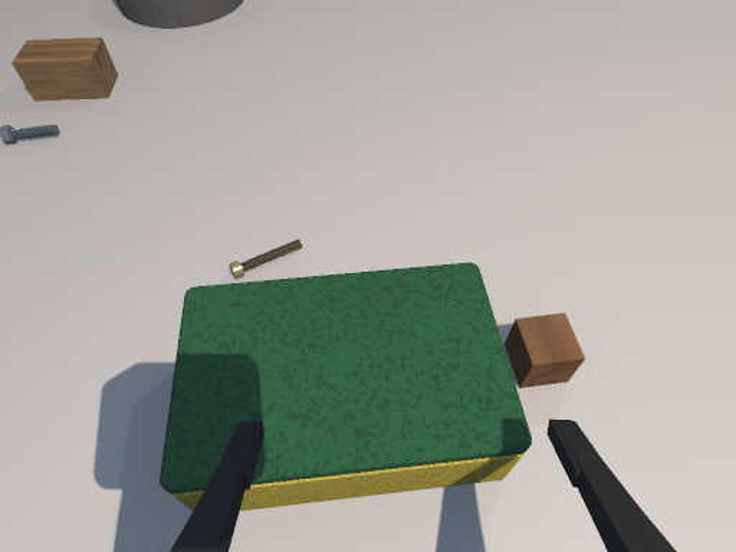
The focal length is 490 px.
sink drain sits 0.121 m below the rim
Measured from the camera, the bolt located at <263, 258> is 0.231 m away.
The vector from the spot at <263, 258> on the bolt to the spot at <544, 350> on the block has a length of 0.129 m.
